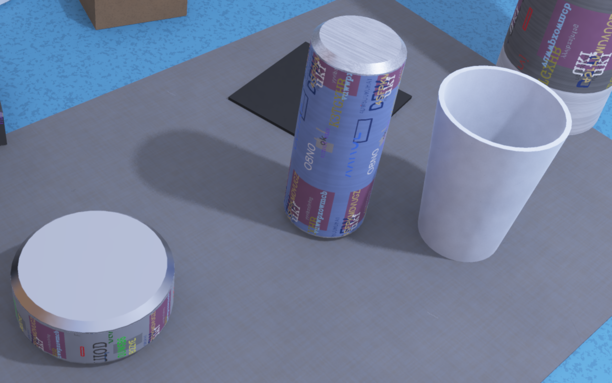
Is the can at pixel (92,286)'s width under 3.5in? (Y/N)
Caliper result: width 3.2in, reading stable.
Y

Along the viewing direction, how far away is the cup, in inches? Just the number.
18.8

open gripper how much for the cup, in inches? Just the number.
2.6

